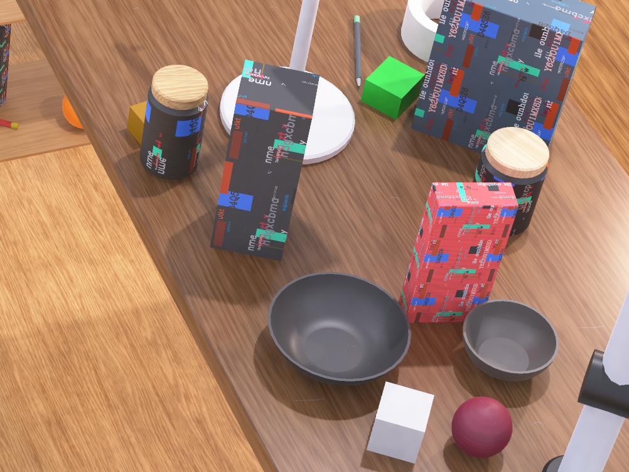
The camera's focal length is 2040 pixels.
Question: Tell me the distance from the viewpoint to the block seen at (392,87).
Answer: 2.4 meters

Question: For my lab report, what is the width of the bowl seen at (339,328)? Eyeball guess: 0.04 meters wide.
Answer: 0.15 meters

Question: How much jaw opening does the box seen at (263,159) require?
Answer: 0.08 meters

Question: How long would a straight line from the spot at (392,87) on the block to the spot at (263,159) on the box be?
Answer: 0.33 meters

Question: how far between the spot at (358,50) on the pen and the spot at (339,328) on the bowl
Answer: 0.45 meters

